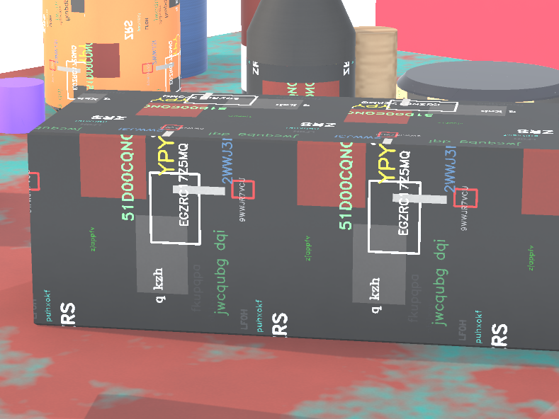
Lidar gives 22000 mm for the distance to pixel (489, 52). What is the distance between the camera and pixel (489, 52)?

22000 mm can't be right. It looks like about 1281 mm.

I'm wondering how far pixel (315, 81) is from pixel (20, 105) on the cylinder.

approx 219 mm

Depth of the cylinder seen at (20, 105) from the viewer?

Approximately 896 mm.

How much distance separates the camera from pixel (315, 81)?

Roughly 731 mm.

